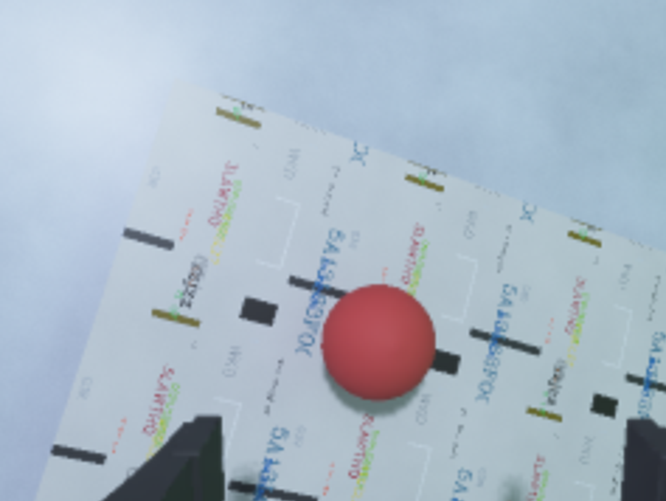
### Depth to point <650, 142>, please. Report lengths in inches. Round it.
11 inches

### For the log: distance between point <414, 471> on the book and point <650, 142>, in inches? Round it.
7 inches

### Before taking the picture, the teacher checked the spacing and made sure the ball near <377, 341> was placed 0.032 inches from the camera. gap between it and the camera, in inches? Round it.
I think there's been a mix-up: it looks like 8 inches, not 0.032 inches.

